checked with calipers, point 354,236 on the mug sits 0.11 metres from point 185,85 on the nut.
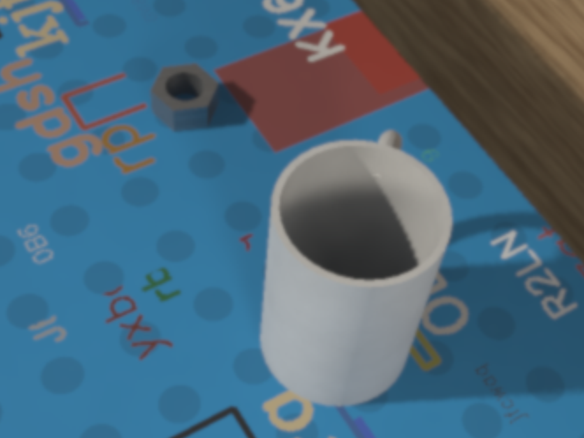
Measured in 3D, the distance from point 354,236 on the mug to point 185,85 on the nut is 0.11 metres.
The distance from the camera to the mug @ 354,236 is 0.328 metres.
